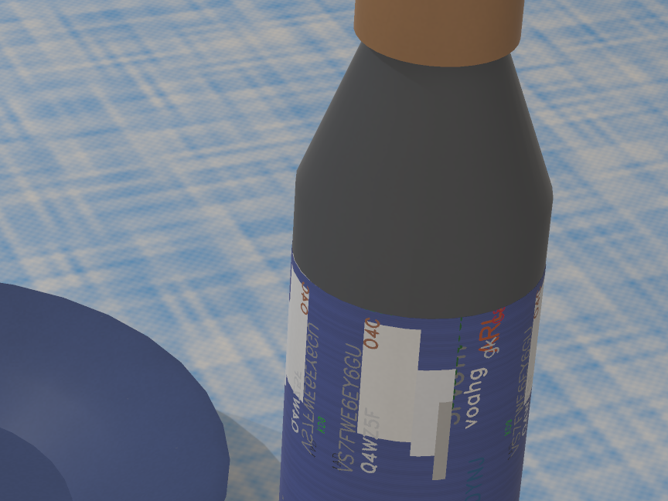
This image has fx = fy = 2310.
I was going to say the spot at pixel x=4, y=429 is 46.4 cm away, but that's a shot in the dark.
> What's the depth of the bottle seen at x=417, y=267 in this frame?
approximately 41.1 cm
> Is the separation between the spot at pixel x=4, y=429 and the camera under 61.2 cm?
yep
